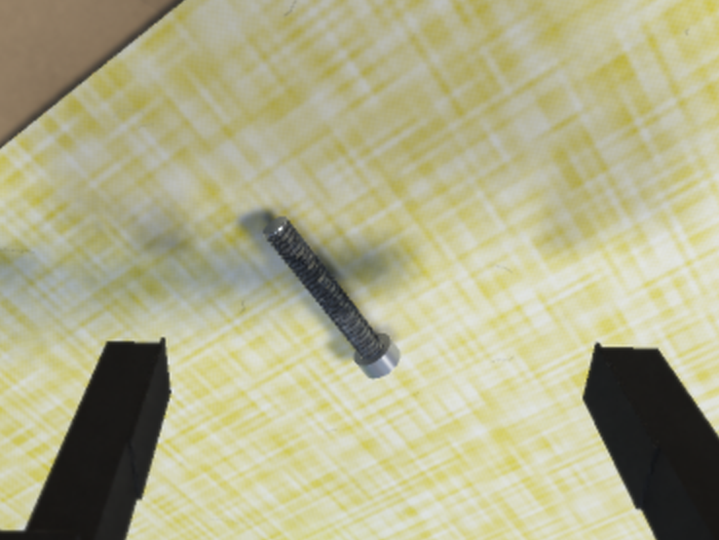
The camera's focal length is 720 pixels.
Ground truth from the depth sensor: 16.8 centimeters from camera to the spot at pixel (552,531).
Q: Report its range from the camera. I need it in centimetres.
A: 16.8 centimeters
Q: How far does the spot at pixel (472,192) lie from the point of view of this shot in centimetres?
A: approx. 12.3 centimeters
